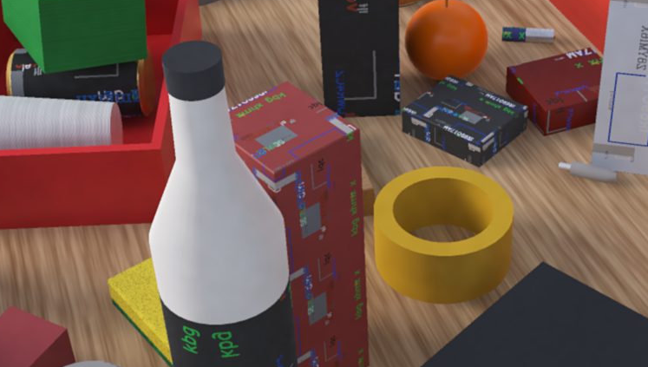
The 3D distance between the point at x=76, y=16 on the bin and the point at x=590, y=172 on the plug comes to 44.5 cm.
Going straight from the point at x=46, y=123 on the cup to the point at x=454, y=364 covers 40.7 cm.
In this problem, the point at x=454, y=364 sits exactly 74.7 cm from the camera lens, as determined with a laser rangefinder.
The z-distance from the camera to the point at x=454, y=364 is 74.7 cm.
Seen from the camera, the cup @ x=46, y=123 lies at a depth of 94.1 cm.
